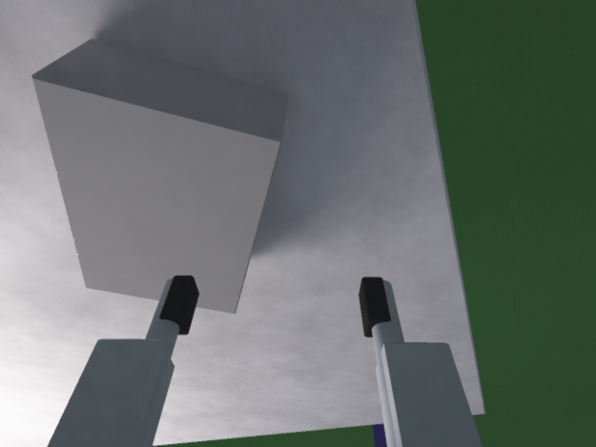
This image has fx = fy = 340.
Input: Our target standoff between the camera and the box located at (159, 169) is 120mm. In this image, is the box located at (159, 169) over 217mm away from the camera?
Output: no
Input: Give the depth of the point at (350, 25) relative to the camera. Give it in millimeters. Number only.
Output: 162
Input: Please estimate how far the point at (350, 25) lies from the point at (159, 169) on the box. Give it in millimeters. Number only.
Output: 112
